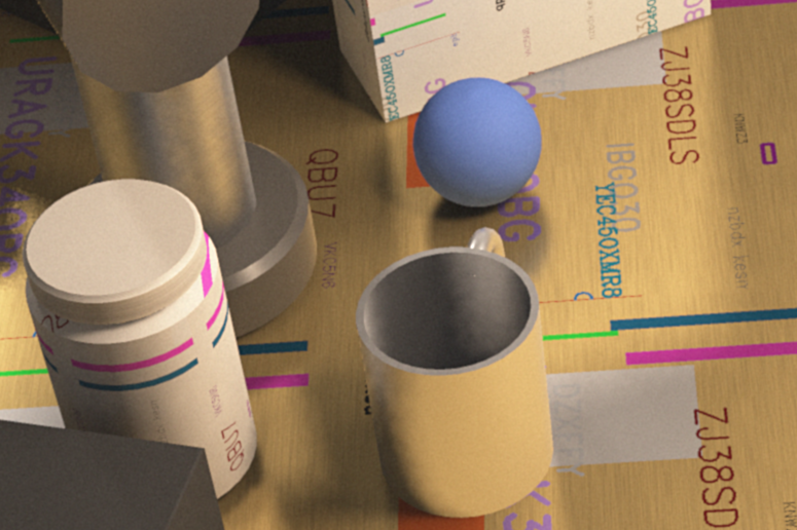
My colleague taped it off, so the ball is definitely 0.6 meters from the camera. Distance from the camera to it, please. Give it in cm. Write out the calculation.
Distance from the camera = 60.0 cm (as stated)
Answer: 60.0 cm
